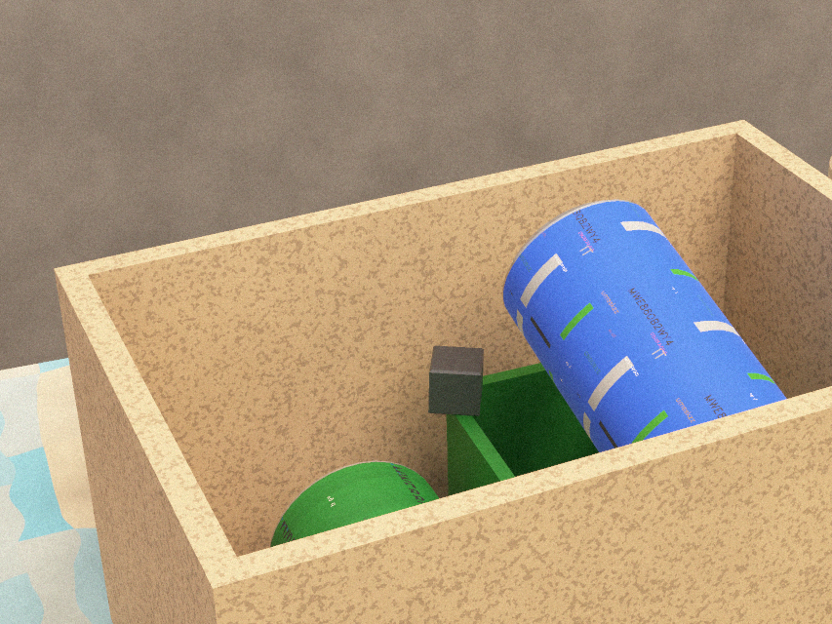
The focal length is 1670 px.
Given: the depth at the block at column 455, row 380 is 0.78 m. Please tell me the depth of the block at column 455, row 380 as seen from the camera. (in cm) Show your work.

Depth = 78.0 cm, as given
No estimate is needed, so the answer is 78.0 cm.
